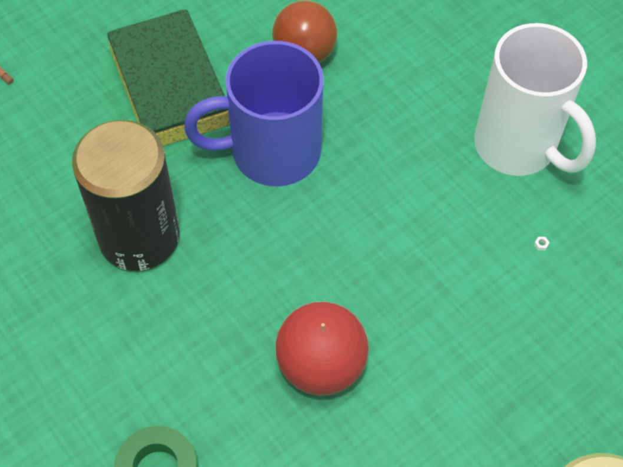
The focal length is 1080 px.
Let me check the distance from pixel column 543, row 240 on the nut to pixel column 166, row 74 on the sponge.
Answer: Around 13.5 in, point to point.
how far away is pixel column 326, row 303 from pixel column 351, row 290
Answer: That's roughly 2.7 in.
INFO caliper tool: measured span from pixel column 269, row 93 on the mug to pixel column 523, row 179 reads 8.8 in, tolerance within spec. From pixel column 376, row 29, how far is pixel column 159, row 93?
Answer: It comes to 8.3 in.
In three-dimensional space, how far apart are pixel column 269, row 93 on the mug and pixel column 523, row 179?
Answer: No need to estimate: it's 8.8 in.
